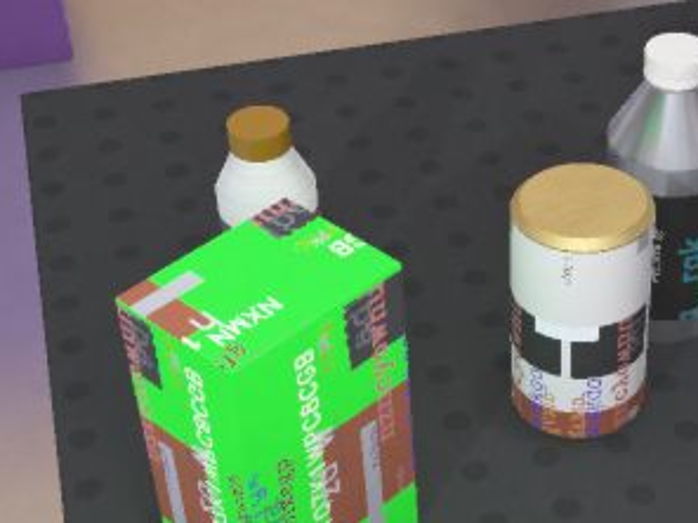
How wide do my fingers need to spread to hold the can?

63 millimetres

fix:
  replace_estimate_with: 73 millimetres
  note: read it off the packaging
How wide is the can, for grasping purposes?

73 millimetres

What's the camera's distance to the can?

890 millimetres

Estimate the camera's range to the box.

774 millimetres

